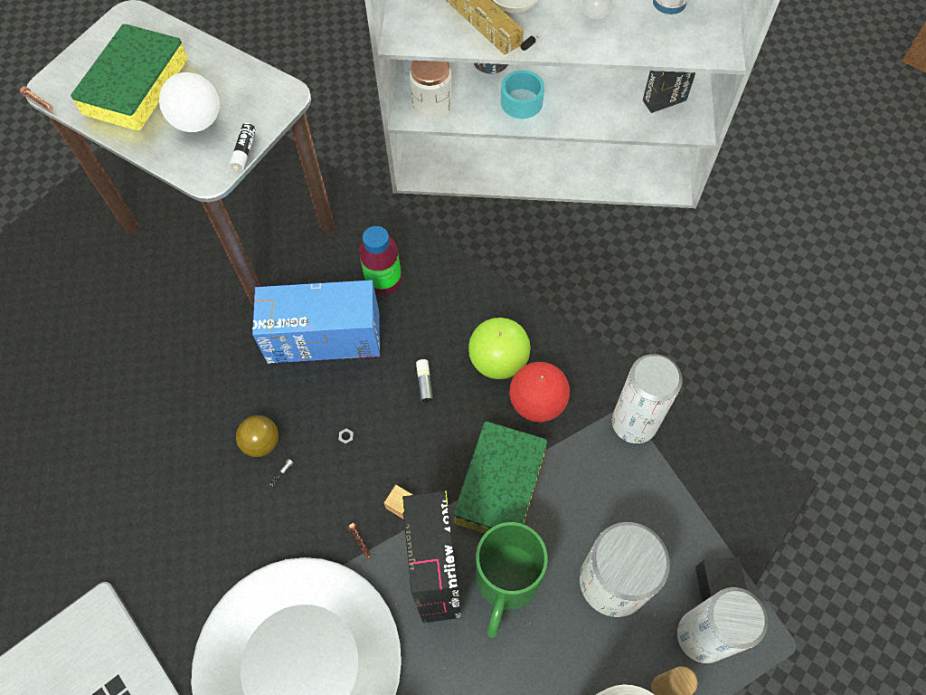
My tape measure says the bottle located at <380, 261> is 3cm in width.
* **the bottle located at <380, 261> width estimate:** 3cm
